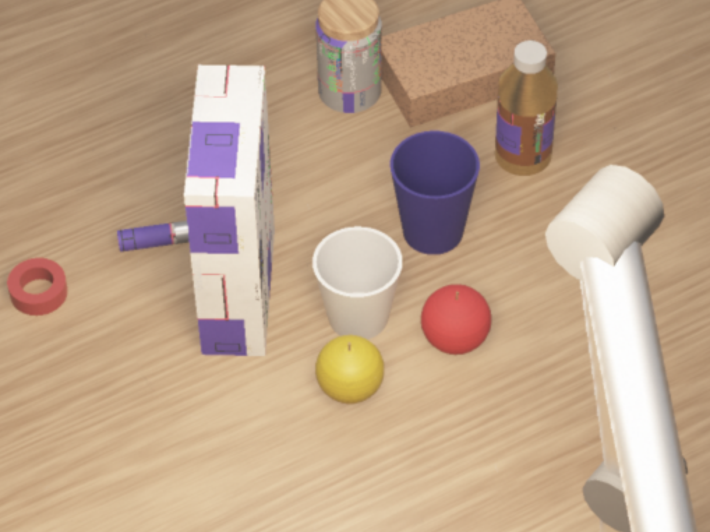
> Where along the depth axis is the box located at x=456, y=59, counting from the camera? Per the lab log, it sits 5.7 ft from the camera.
5.7 ft
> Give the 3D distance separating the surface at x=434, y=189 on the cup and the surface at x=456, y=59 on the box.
0.4 ft
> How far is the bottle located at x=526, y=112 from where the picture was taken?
5.4 ft
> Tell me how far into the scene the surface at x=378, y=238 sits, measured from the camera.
5.2 ft
